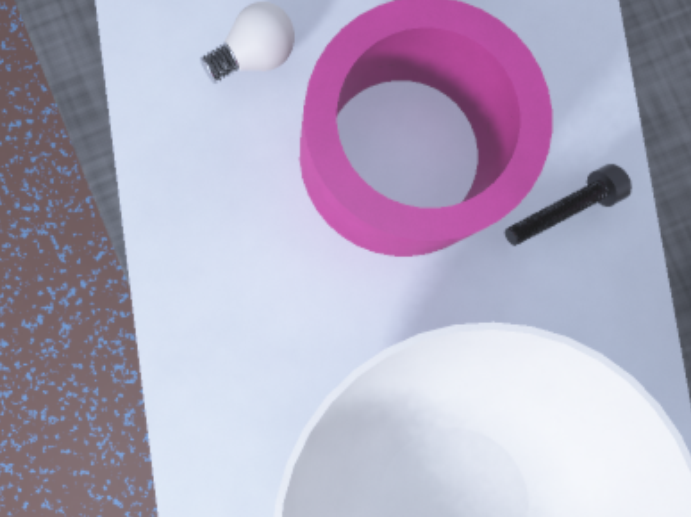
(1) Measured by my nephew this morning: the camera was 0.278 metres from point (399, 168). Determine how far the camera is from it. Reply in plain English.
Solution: That's given as 0.278 metres.
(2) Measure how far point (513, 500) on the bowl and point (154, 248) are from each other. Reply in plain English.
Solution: Straight line: 0.211 metres.
